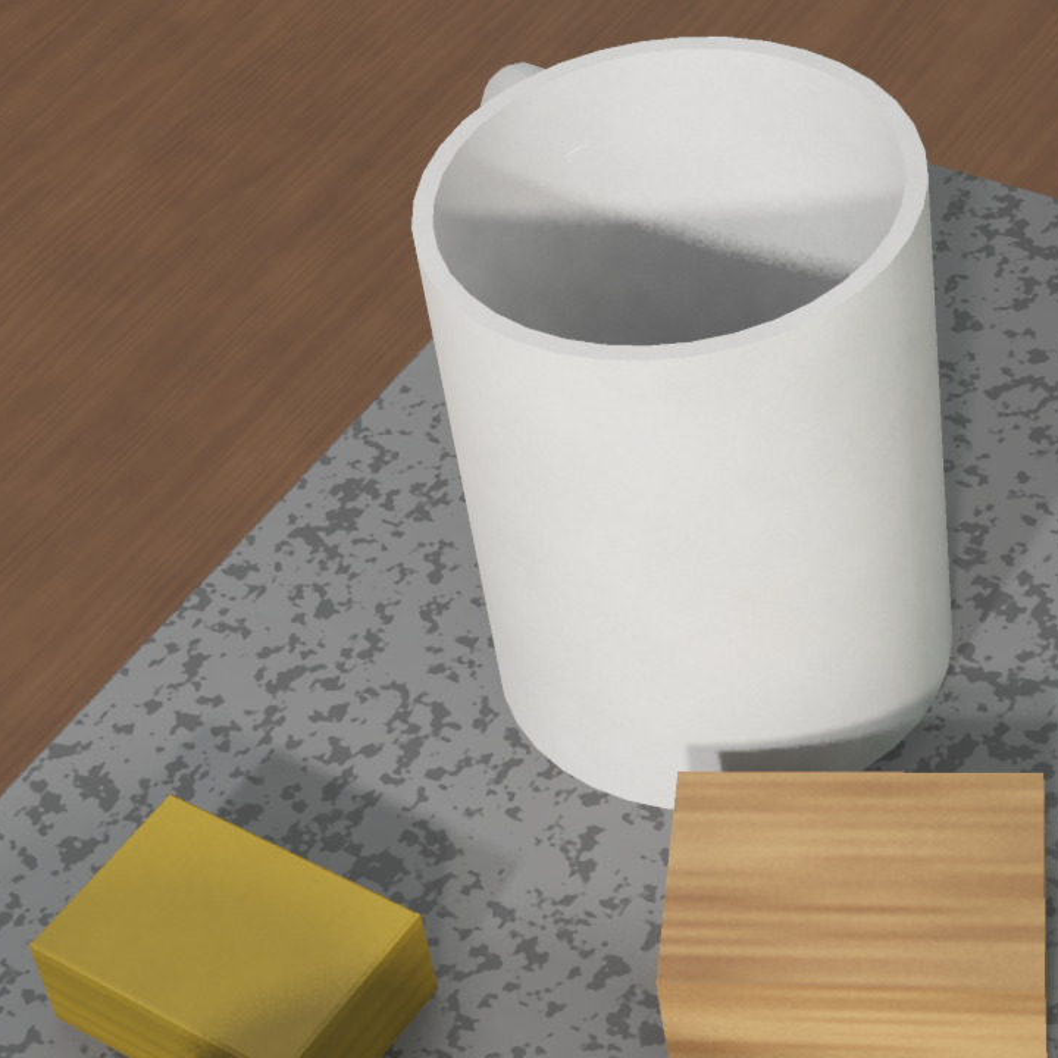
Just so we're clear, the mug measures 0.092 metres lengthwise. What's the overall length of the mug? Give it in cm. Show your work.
Real size ≈ 9.2 cm (from the question)
No estimate is needed, so the answer is 9.2 cm.
